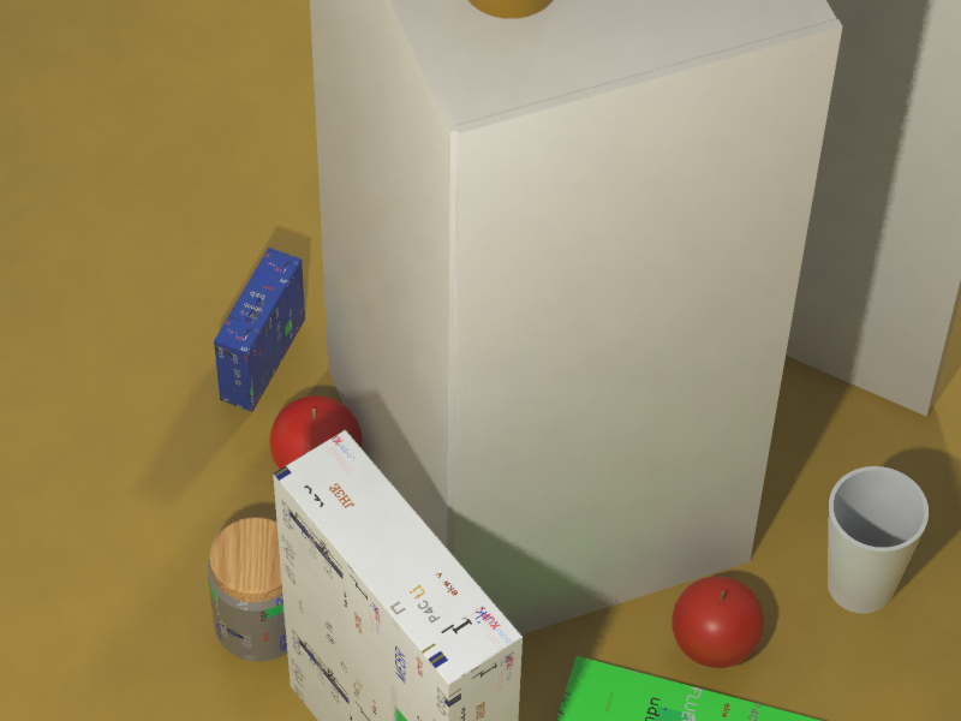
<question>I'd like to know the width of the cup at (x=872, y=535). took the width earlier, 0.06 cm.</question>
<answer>It looks closer to 0.06 meters, so I'd double-check that 0.06 cm.</answer>
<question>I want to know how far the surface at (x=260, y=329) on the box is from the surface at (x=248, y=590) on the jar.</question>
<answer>0.22 meters</answer>
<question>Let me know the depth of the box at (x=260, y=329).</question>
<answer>2.09 meters</answer>
